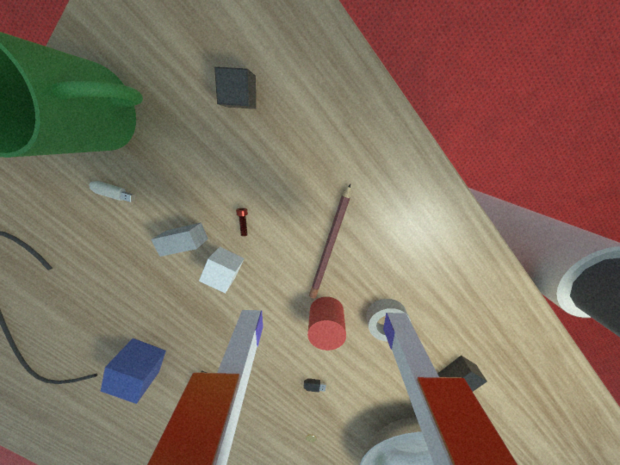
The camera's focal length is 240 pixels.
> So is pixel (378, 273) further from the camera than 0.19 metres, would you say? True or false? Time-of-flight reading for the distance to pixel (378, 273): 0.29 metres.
True
